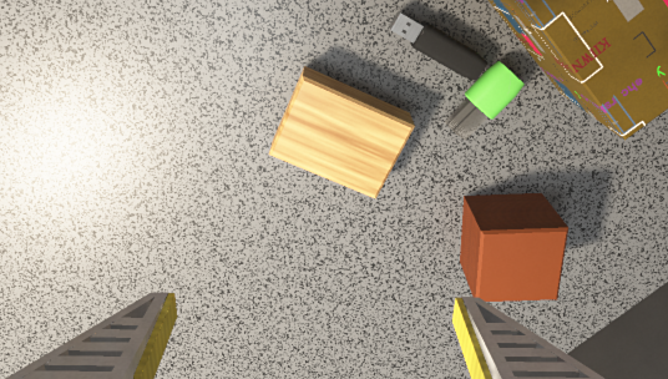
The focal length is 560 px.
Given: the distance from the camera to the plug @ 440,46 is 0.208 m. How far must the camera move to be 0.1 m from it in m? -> 0.108 m
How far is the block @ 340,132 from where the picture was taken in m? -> ~0.213 m
